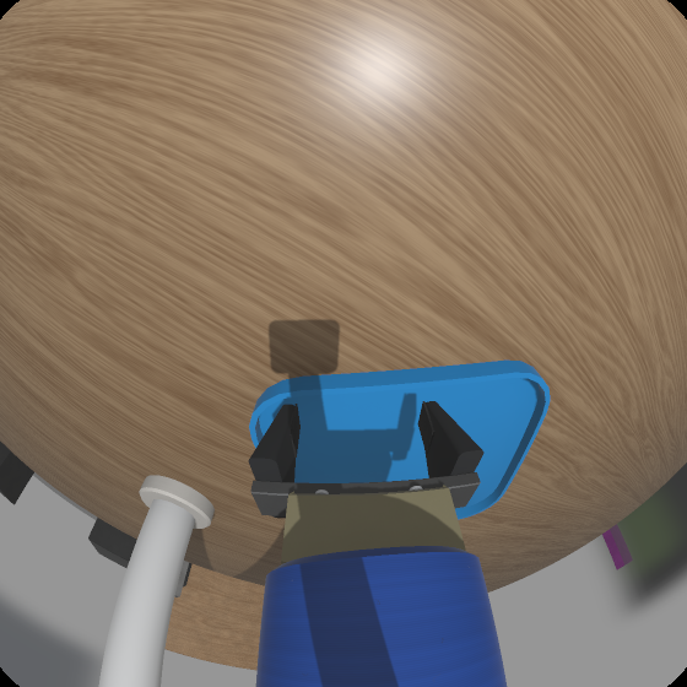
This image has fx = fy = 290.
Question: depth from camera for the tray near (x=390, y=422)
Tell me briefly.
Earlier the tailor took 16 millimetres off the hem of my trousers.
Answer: The tray near (x=390, y=422) has a depth from the camera of 190 millimetres.

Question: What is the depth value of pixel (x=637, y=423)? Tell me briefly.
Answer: The camera sees pixel (x=637, y=423) at a depth of 216 millimetres.

